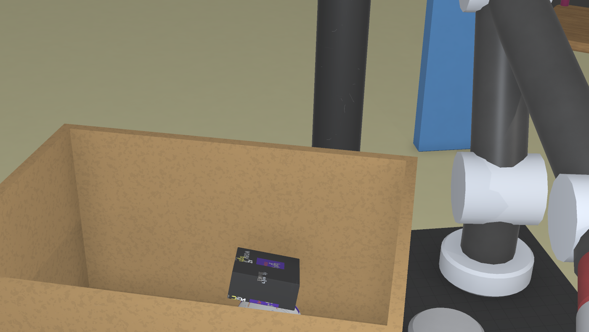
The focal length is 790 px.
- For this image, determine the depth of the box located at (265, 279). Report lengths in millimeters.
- 816 mm
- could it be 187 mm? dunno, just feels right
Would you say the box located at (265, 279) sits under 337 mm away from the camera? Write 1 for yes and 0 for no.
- 0
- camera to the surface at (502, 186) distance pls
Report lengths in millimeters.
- 936 mm
